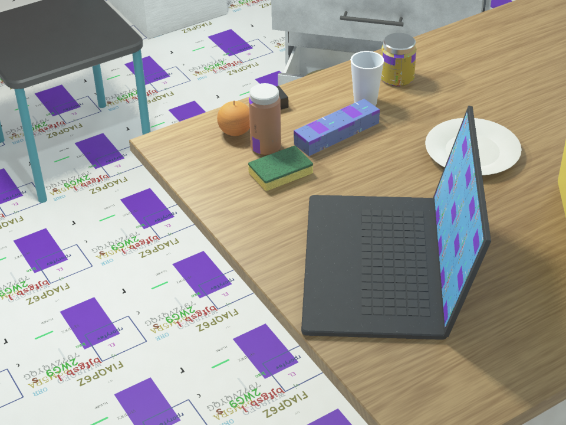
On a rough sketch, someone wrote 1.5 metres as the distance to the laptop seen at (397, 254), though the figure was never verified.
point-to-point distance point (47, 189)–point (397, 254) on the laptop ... 1.9 metres
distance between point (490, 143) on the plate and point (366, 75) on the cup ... 0.3 metres
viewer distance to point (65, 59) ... 3.2 metres
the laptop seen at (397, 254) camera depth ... 1.8 metres
